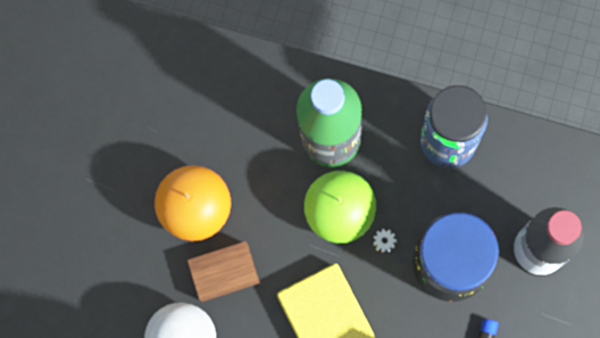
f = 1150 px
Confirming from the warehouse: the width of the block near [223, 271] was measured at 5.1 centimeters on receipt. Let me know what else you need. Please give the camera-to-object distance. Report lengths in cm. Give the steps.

Physical size = 5.1 cm (your figure)
Edges: (217, 252), (230, 292)
Apparent size = √((230 - 217)² + (292 - 252)²) = 42 px
Depth = focal length × physical size / apparent size = 1150 × 5.1 / 42 = 139.6 cm
